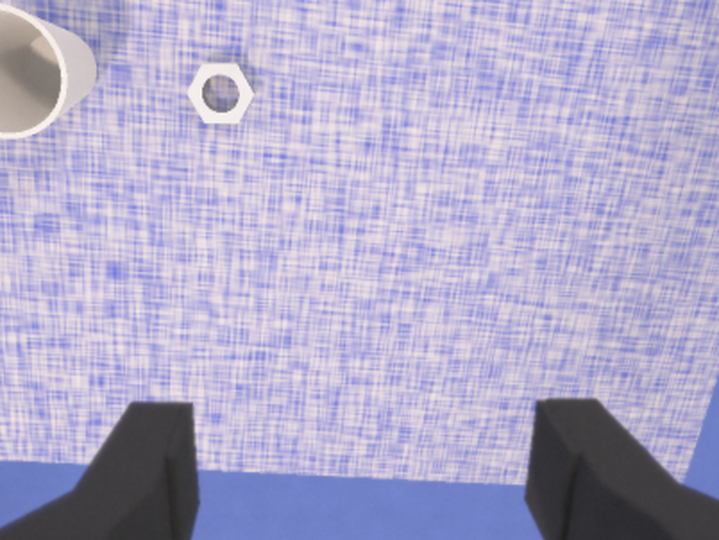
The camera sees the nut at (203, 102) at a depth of 44.1 centimeters.
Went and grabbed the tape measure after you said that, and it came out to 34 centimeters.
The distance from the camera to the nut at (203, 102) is 34 centimeters.
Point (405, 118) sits 36.9 centimeters from the camera.
